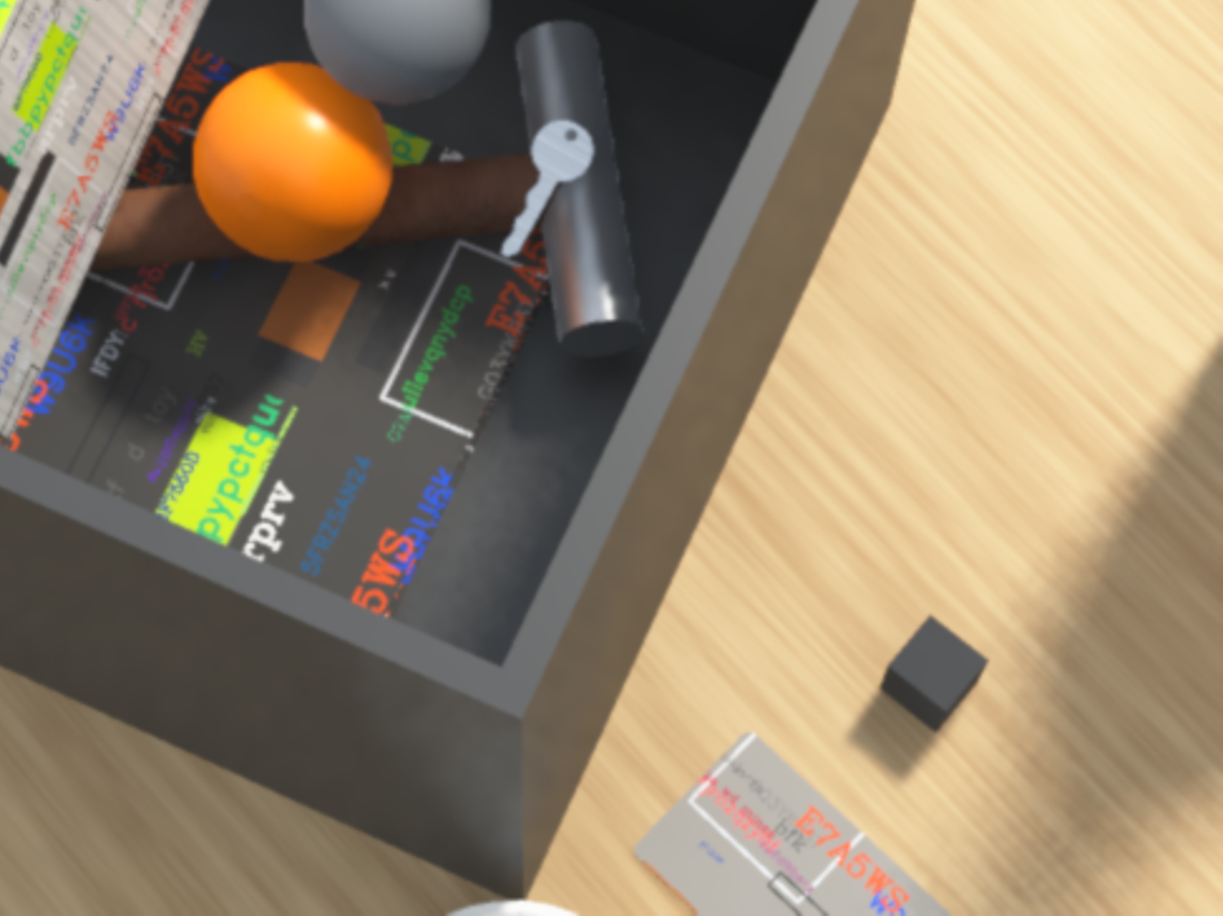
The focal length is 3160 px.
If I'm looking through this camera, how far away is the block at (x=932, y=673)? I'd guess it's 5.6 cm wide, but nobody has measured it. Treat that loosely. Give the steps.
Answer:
Physical size ≈ 2.4 cm
Opposite edges: (901, 648), (964, 698)
Size in pixels = √((964 - 901)² + (698 - 648)²) = 80 px
Depth = focal length · physical size / size in pixels = 3160 · 2.4 / 80 = 94.8 cm
